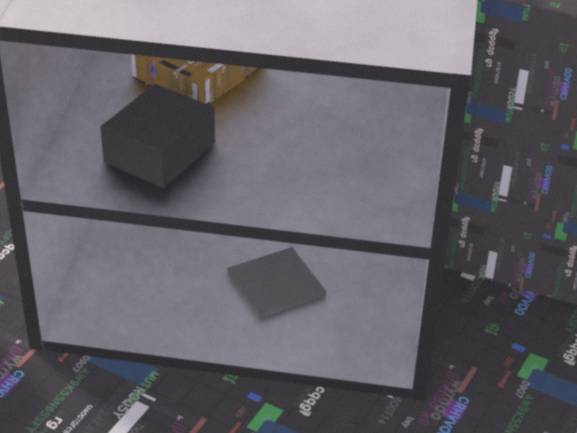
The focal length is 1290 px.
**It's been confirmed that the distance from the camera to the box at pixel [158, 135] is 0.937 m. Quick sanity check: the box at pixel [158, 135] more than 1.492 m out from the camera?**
Nope.

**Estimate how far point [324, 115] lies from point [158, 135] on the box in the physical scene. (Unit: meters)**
Around 0.149 m.

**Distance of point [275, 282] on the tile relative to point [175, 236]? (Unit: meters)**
Around 0.108 m.

